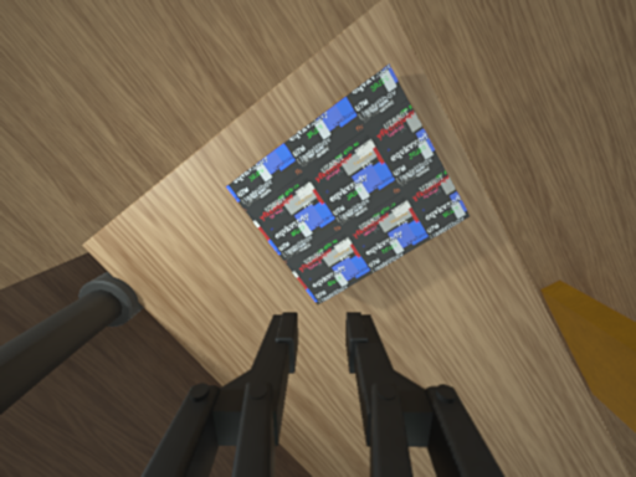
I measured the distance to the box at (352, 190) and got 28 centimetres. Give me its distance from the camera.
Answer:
28 centimetres.
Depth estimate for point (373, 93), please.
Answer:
25.2 centimetres.
